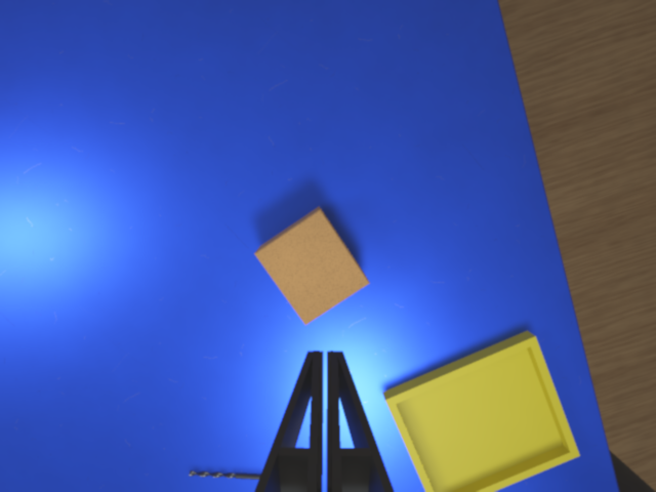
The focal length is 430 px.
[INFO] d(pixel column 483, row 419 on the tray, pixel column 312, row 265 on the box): 19.9 cm
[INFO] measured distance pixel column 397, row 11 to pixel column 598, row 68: 99.7 cm
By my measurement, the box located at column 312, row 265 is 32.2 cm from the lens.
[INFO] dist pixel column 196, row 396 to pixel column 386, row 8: 35.5 cm
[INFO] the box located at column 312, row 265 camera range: 32.2 cm
